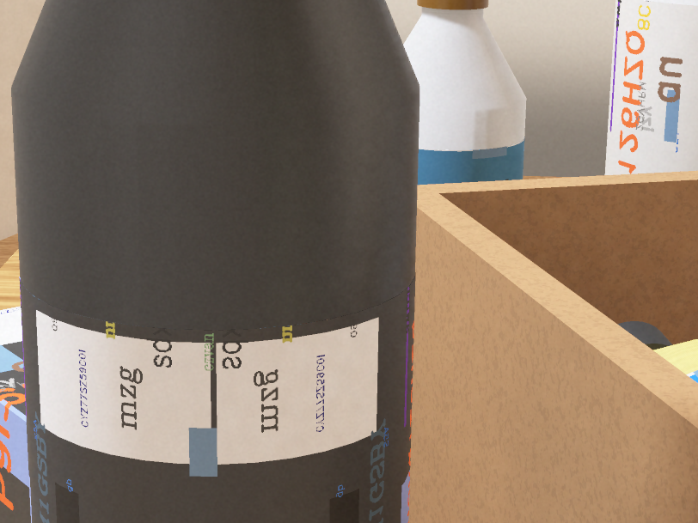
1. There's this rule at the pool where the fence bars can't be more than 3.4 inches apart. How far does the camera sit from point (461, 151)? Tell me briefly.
Somewhere near 25.3 inches.
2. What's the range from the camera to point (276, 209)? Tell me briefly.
10.5 inches from the camera.
